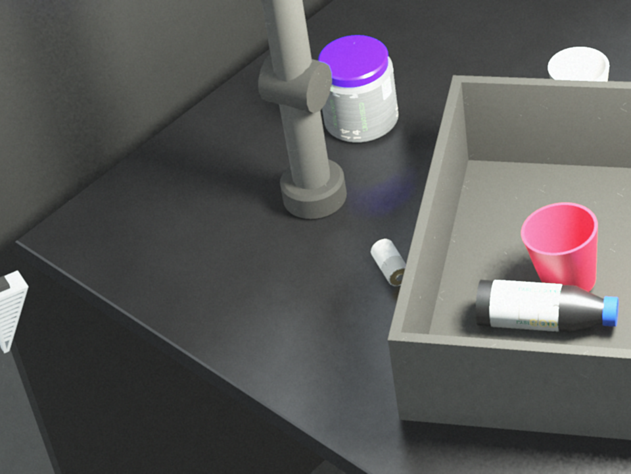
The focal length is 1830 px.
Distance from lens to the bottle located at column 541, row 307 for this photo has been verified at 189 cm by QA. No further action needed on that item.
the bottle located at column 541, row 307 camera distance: 189 cm
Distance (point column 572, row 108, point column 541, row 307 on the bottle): 27 cm
